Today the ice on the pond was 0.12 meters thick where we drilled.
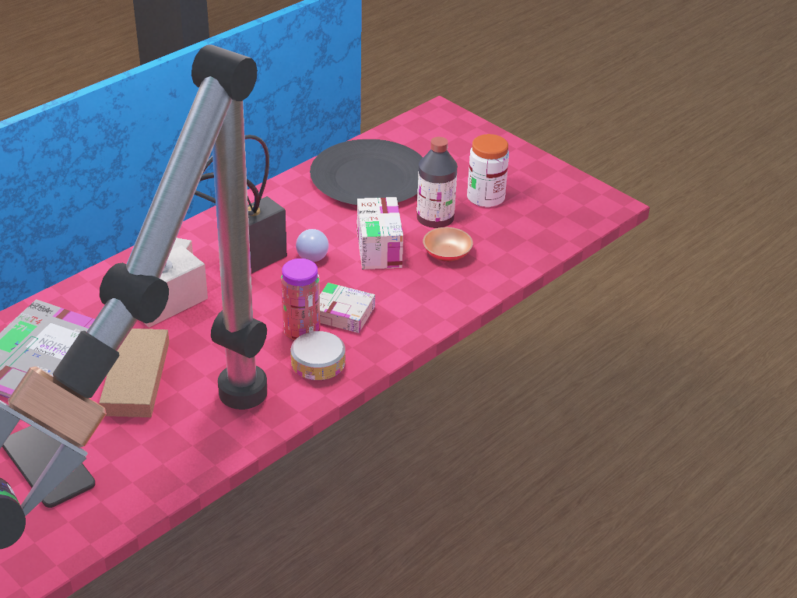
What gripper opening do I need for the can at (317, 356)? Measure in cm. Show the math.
Distance from the camera ≈ 198.9 cm
Opposite edges: (291, 355), (345, 355)
Span in pixels = 345 - 291 = 54 px
Focal length ≈ 1290 px
Physical span = distance from the camera * span in pixels / focal length = 198.9 * 54 / 1290 = 8.3 cm
